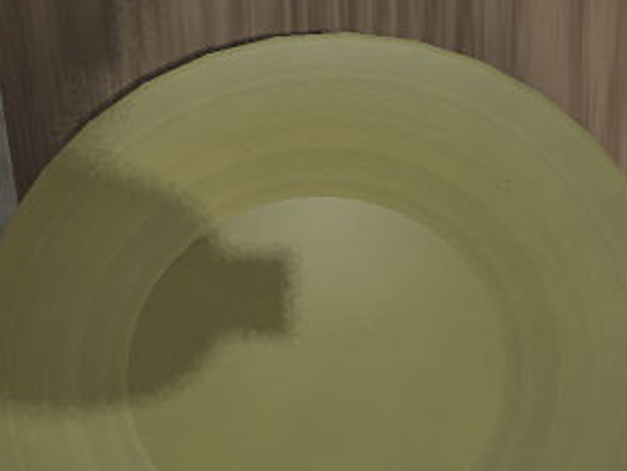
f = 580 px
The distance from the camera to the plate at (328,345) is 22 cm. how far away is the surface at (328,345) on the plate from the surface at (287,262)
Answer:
3.6 cm
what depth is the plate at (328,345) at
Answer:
22 cm
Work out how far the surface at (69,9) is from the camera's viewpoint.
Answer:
18.9 cm
